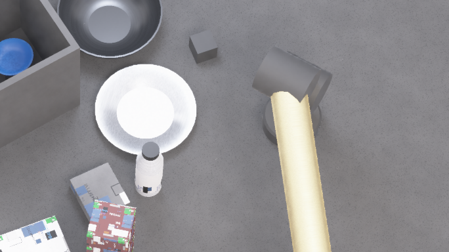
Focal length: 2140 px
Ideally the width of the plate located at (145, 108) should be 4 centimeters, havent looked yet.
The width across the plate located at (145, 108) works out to 18 centimeters.
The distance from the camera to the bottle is 365 centimeters.
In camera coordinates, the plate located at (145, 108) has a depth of 381 centimeters.
